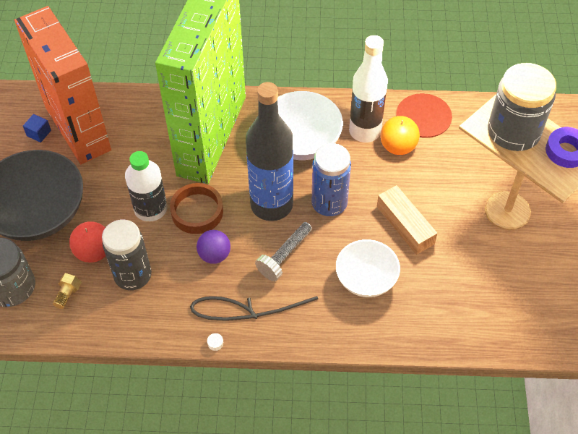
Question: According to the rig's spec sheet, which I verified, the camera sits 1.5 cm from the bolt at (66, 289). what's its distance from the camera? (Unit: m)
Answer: About 1.47 metres, going by the photo. Is 1.5 cm a typo?

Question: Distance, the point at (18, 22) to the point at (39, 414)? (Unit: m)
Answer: approx. 1.11 metres

